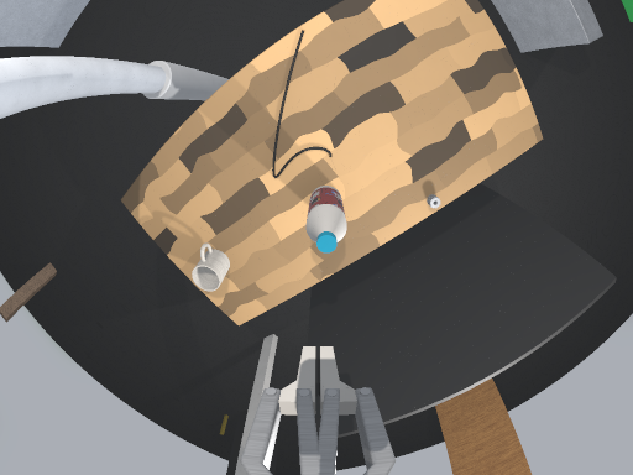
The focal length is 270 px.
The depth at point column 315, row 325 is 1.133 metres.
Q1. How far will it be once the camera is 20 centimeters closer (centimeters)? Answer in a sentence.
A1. That comes to 93.3 centimeters.

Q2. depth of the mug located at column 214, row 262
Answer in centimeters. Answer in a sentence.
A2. The mug located at column 214, row 262 has a depth from the camera of 60.1 centimeters.

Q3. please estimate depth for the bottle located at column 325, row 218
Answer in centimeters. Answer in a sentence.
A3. The depth of the bottle located at column 325, row 218 is 42.7 centimeters.

